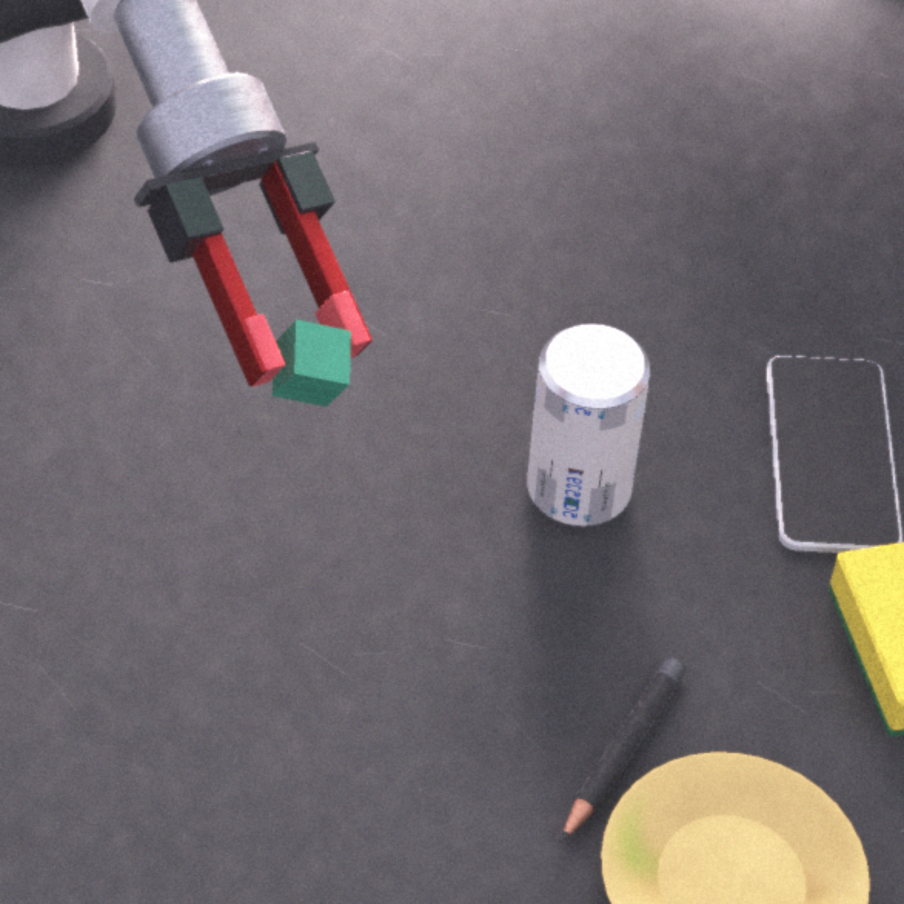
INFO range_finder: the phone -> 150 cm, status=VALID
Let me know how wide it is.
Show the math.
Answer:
Distance: about 150.0 cm (as stated)
Opposite edges: (774, 456), (891, 448)
Size in the image = sqrt((891 - 774)^2 + (456 - 448)^2) = 117 px
Focal length: about 2300 px
Real size = distance * size in the image / focal length = 150.0 * 117 / 2300 = 7.6 cm
